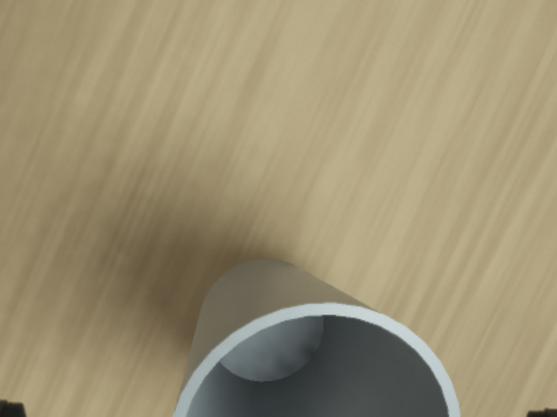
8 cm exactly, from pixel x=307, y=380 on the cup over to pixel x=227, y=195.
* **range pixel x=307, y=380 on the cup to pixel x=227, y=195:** 8 cm
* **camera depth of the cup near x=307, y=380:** 26 cm
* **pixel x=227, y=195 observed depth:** 26 cm
